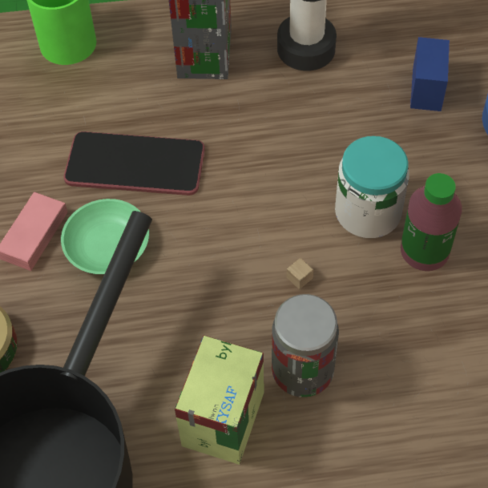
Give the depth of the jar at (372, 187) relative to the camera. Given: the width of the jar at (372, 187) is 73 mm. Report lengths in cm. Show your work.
Real size = 7.3 cm (your figure)
Endpoints: (337, 180), (405, 193)
Size in the image = √((405 - 337)² + (193 - 180)²) = 69 px
Focal length ≈ 1020 px
Distance = focal length · real size / size in the image = 1020 · 7.3 / 69 = 107.9 cm
